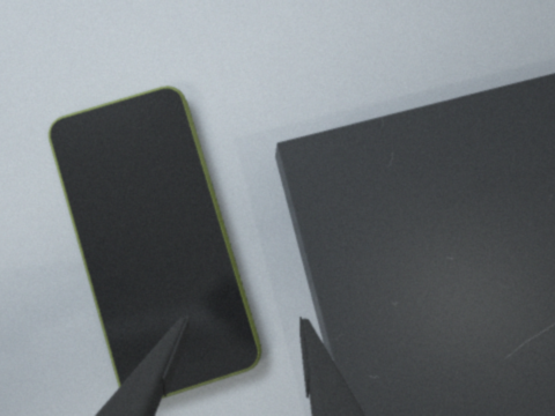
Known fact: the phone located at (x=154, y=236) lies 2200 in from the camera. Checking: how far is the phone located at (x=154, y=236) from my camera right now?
It looks closer to 9.4 in, so I'd double-check that 2200 in.
